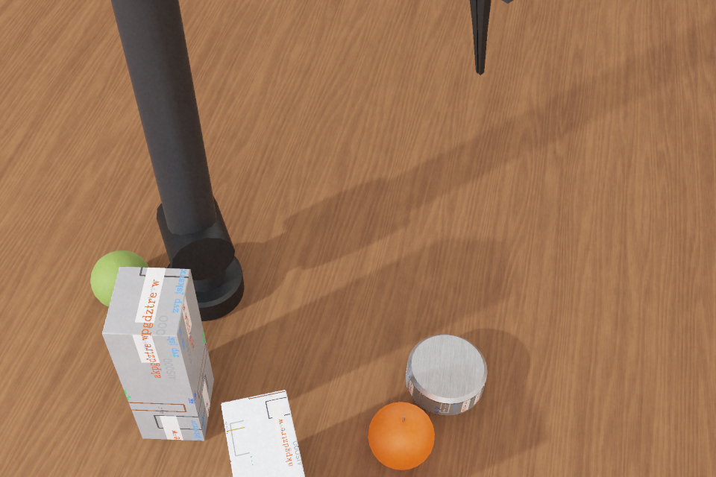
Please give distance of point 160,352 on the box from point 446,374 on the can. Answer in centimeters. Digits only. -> 30.7
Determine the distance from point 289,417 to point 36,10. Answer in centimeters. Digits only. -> 90.1
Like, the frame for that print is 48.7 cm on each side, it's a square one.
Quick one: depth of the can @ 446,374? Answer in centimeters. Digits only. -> 87.8
